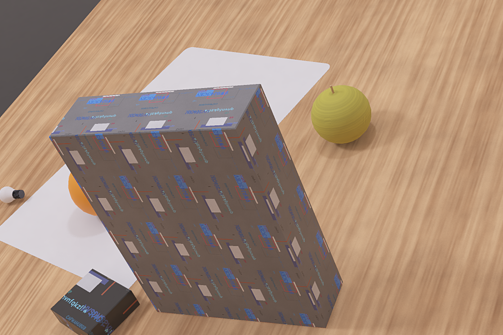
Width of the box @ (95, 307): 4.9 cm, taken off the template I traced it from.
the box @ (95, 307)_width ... 4.9 cm
